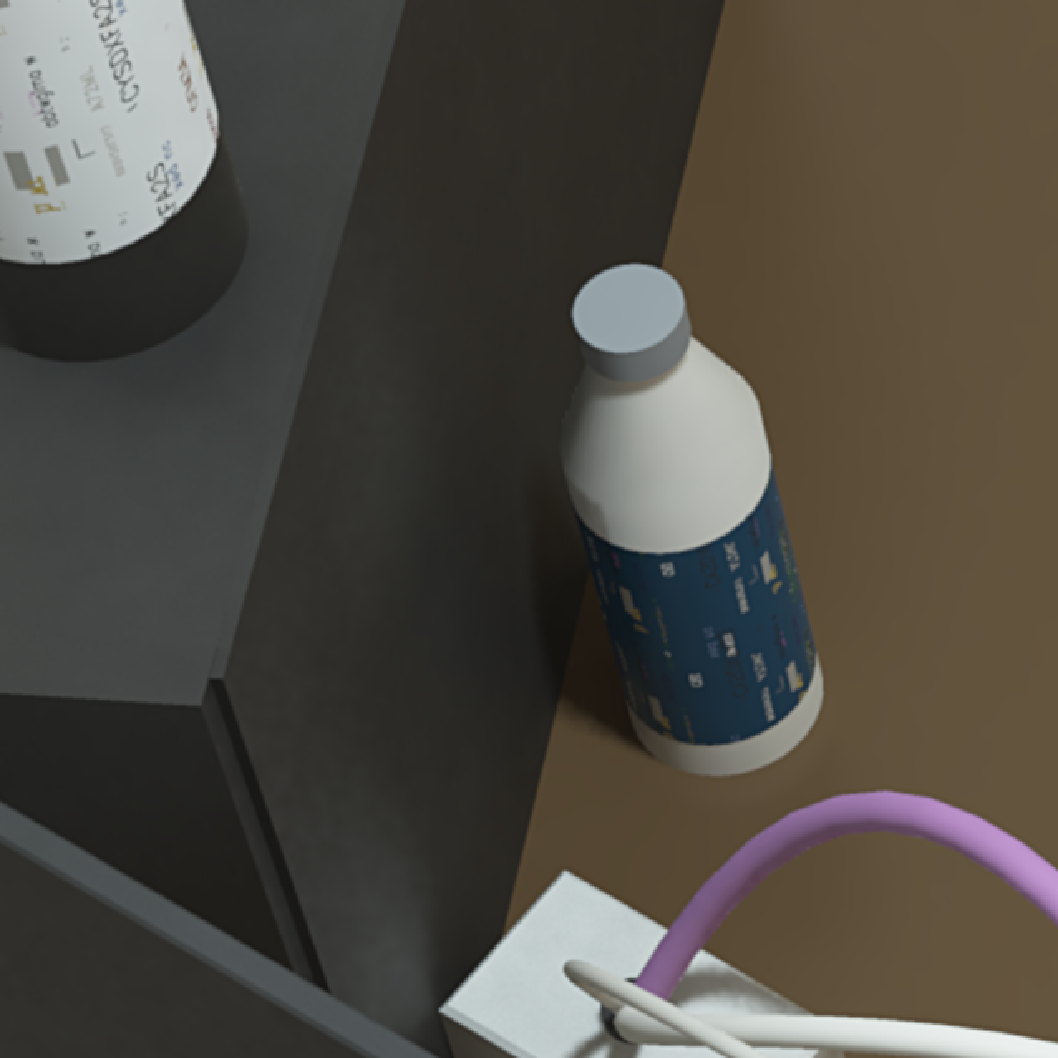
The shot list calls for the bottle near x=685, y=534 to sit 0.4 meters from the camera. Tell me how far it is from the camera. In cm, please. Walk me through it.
Actual size ≈ 5.5 cm
Edges: (583, 543), (778, 495)
Size in the image = sqrt((778 - 583)^2 + (543 - 495)^2) = 201 px
Focal length ≈ 7520 px
Distance from the camera = focal length * actual size / size in the image = 7520 * 5.5 / 201 = 205.8 cm
